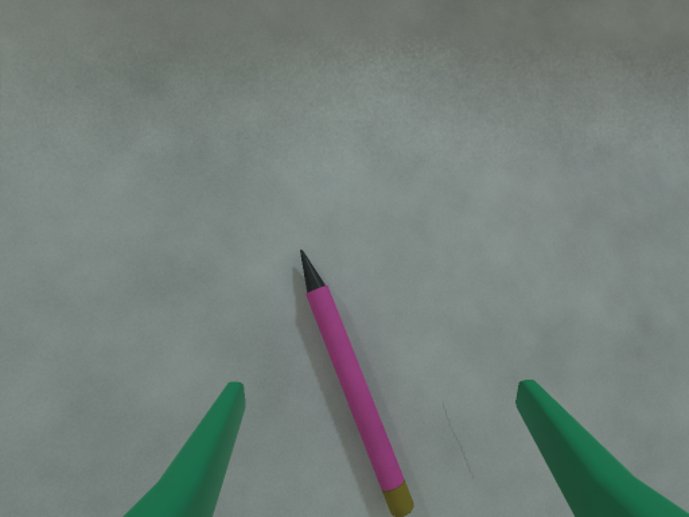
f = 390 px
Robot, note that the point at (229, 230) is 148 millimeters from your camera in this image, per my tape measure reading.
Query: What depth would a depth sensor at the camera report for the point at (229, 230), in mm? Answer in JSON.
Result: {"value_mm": 148}
